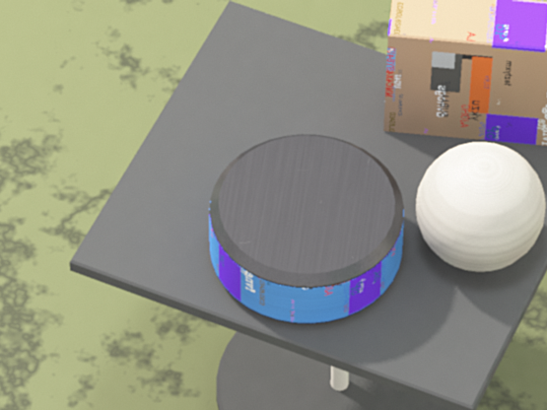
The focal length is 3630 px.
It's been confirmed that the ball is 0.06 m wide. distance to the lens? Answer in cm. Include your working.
Real size = 6.0 cm (your figure)
Edges: (429, 245), (531, 168)
Apparent size = sqrt((531 - 429)^2 + (245 - 168)^2) = 128 px
Depth = focal length * real size / apparent size = 3630 * 6.0 / 128 = 170.2 cm
